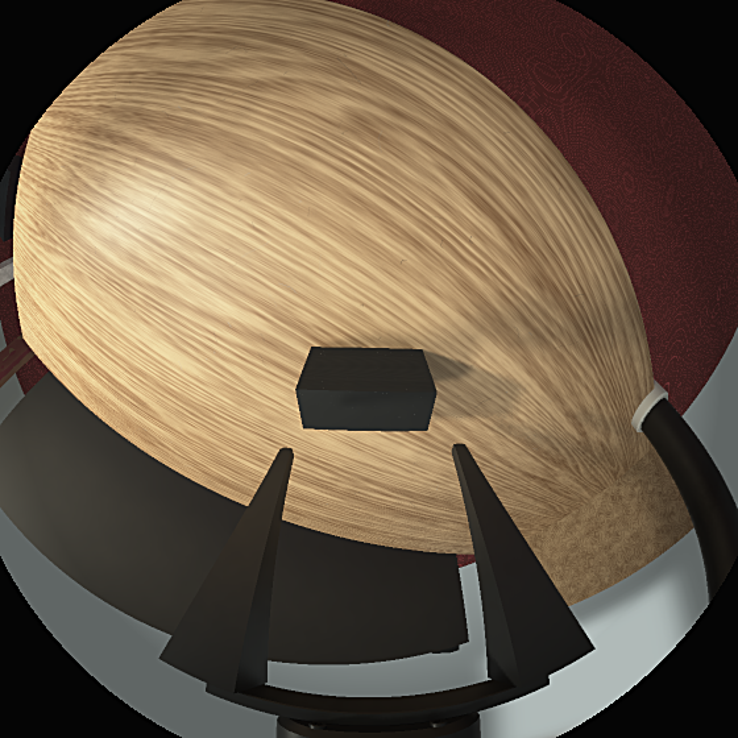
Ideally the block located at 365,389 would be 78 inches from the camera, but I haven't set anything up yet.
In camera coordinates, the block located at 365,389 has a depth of 6 inches.
